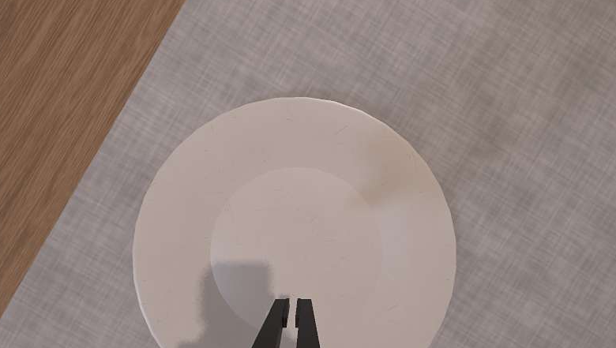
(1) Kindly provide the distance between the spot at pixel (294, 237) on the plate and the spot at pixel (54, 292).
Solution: 8.1 inches.
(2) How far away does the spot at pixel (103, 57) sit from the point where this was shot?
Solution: 36.9 inches.
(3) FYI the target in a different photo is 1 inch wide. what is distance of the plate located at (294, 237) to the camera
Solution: 9.4 inches.
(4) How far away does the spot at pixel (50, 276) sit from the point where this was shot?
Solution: 9.5 inches.
